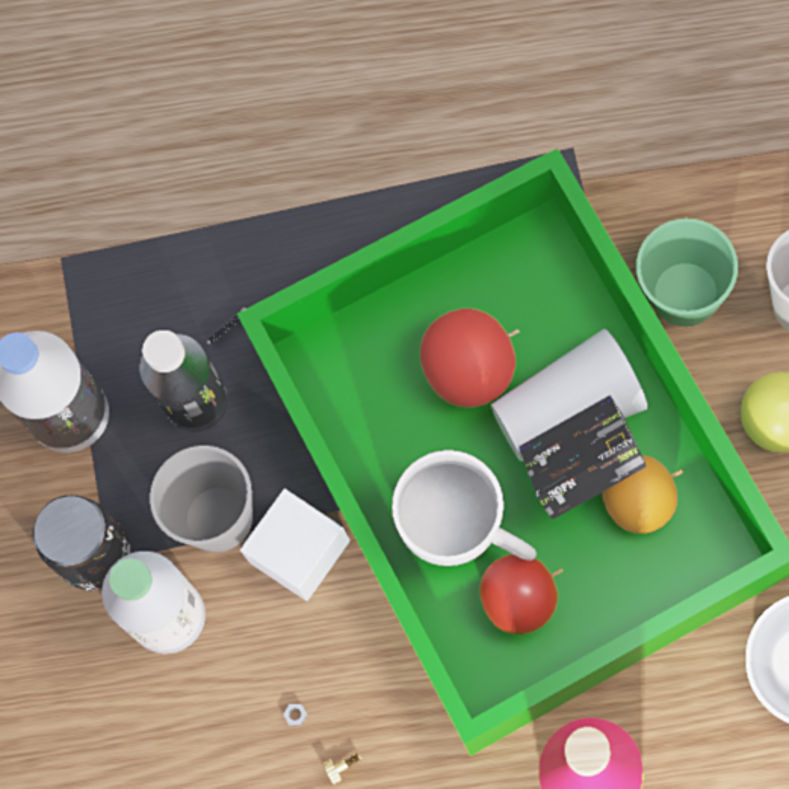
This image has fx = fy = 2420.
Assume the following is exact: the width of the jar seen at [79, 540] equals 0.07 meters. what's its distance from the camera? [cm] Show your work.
Actual size = 7.0 cm (given)
Edges: (45, 506), (108, 569)
Apparent size = sqrt((108 - 45)**2 + (569 - 506)**2) = 89 px
Distance = focal length * actual size / apparent size = 2420 * 7.0 / 89 = 190.3 cm
